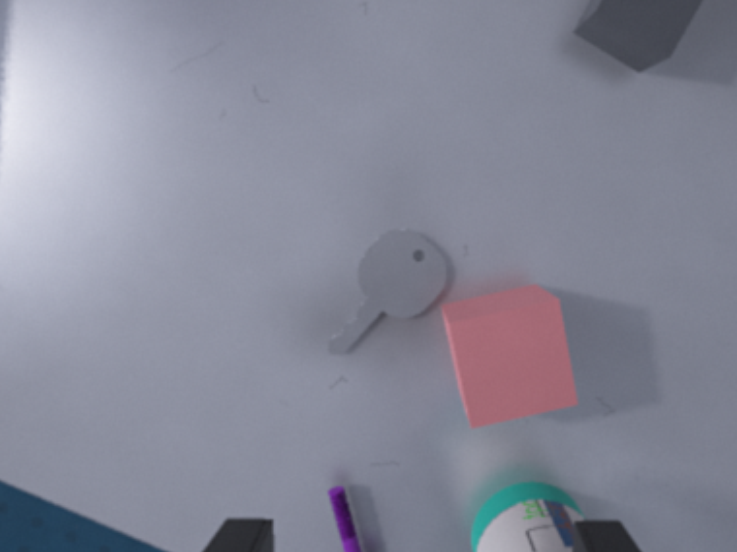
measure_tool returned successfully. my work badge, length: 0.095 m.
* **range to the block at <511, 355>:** 0.195 m
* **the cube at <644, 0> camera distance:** 0.189 m
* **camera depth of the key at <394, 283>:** 0.225 m
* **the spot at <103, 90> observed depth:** 0.225 m
